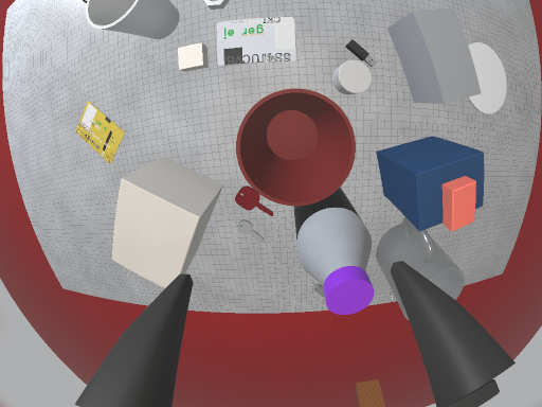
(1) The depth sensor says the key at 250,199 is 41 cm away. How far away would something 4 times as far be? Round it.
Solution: 164 cm
